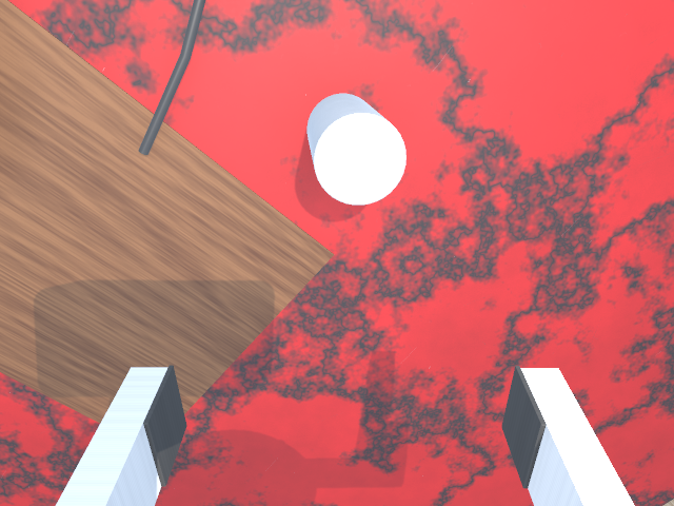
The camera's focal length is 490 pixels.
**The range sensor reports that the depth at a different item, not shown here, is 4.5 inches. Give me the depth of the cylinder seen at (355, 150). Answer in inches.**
8.9

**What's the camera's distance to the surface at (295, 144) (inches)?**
12

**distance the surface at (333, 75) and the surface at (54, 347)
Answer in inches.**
10.6

